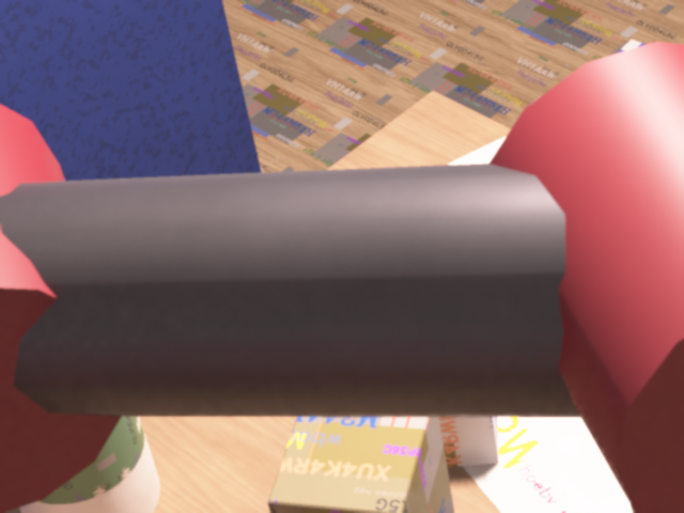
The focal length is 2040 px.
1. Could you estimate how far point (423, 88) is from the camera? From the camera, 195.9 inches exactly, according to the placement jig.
195.9 inches
